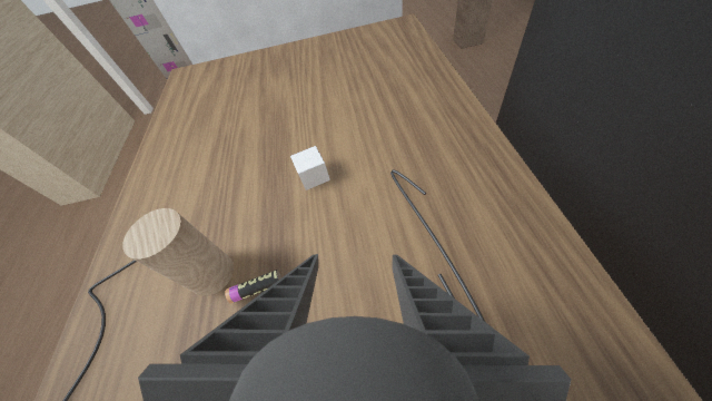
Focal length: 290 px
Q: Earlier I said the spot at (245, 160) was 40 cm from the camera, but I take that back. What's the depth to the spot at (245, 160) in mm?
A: 389 millimeters
